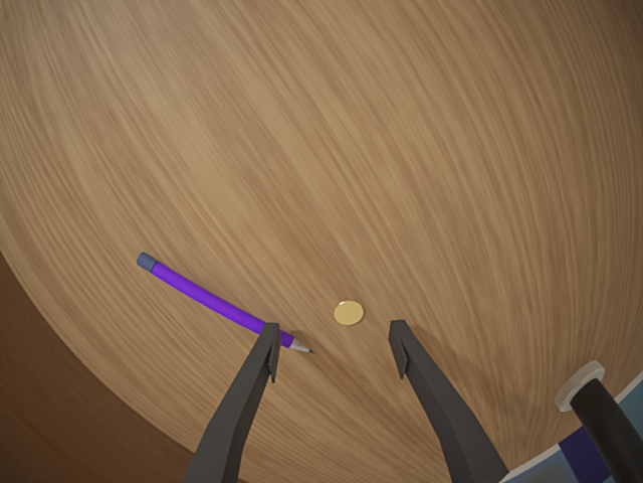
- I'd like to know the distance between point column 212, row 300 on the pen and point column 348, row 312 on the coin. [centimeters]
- about 9.2 cm
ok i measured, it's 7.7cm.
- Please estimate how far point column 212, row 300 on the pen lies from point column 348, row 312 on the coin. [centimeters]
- 7.7 cm
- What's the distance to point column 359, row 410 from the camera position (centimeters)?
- about 19.8 cm
